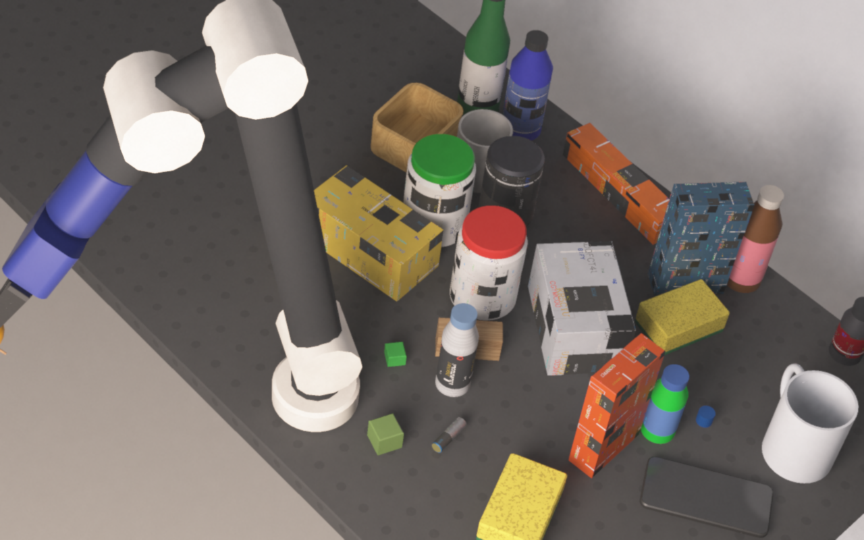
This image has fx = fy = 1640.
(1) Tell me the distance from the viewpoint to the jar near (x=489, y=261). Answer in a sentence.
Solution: The range from the camera to the jar near (x=489, y=261) is 1.96 m.
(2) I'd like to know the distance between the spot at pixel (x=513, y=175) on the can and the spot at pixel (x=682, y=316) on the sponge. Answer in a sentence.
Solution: The Euclidean distance from the spot at pixel (x=513, y=175) on the can to the spot at pixel (x=682, y=316) on the sponge measures 0.28 m.
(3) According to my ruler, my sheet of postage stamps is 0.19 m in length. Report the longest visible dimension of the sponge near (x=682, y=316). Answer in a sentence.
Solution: The overall length of the sponge near (x=682, y=316) works out to 0.1 m.
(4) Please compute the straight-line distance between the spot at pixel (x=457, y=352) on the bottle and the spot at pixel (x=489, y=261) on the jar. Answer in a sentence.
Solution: The segment joining the spot at pixel (x=457, y=352) on the bottle and the spot at pixel (x=489, y=261) on the jar has a length of 0.13 m.
